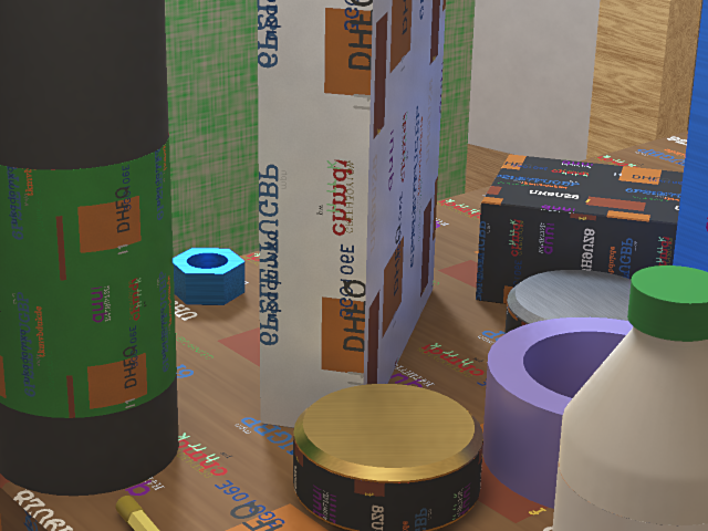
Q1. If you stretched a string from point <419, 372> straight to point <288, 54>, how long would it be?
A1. 21cm.

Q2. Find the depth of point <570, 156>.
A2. 386.1cm.

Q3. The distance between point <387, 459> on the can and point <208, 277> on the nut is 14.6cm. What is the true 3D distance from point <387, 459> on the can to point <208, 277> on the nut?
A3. 14.6cm.

